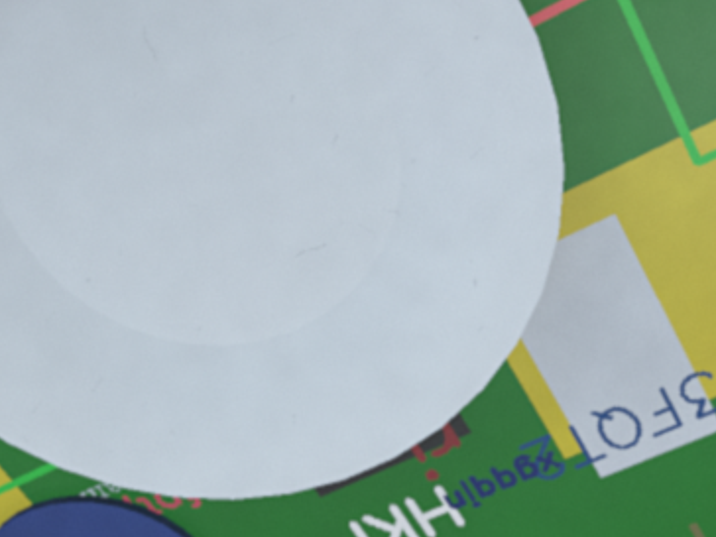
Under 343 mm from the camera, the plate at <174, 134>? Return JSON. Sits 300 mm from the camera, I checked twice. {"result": true}
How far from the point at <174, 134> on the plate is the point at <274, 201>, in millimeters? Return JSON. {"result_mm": 35}
